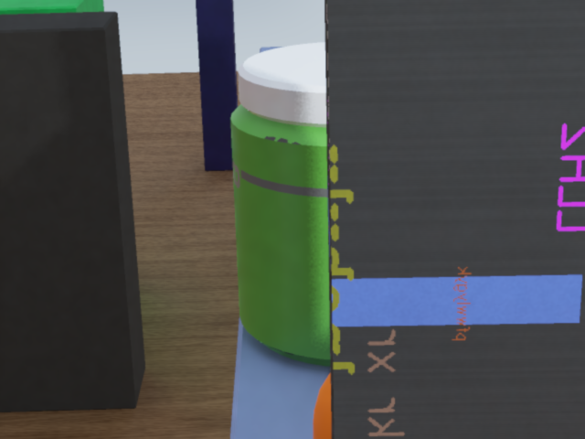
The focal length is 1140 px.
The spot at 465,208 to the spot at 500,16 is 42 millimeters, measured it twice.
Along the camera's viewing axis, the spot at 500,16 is 234 millimeters out.
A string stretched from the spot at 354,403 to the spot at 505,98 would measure 79 millimeters.
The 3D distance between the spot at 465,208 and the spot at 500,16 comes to 42 millimeters.
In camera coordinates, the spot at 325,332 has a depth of 508 millimeters.
